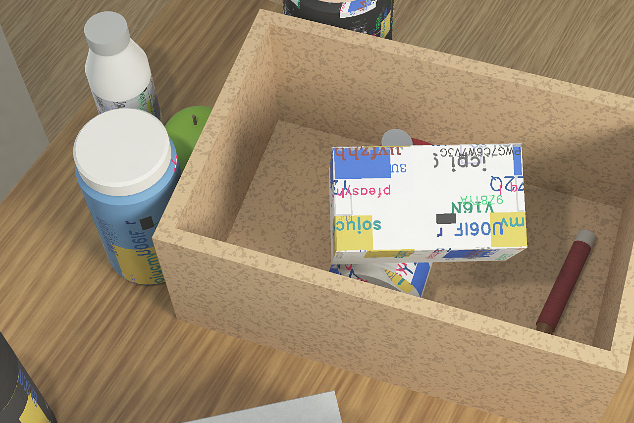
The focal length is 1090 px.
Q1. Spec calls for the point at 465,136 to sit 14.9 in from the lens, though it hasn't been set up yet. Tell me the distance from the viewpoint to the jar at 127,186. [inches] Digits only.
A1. 27.3

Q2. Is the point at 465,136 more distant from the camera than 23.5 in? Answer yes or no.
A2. yes

